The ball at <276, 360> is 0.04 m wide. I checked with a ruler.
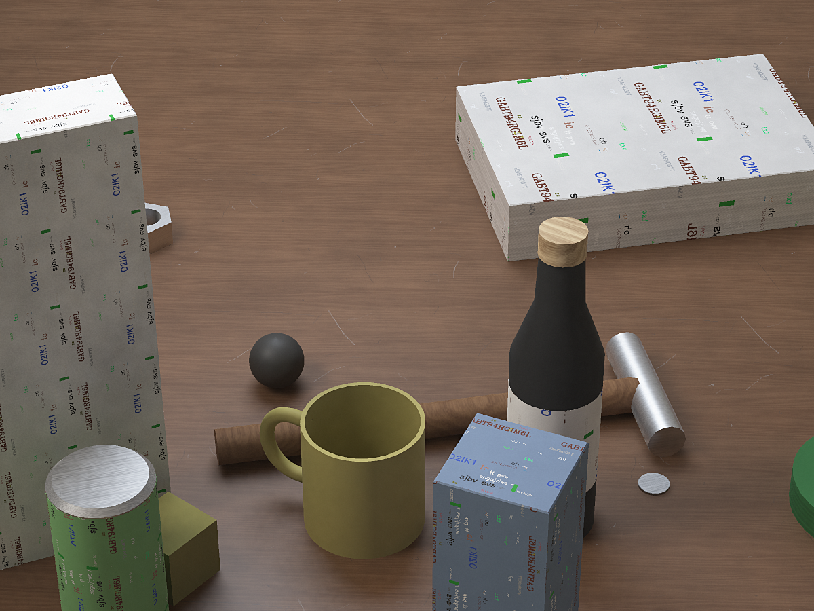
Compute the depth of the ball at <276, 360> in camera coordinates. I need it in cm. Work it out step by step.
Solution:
Actual span ≈ 4.0 cm (your figure)
Opposite edges: (249, 360), (304, 360)
Apparent span = 304 - 249 = 55 px
Focal length ≈ 2100 px
Depth = focal length · actual span / apparent span = 2100 · 4.0 / 55 = 152.7 cm
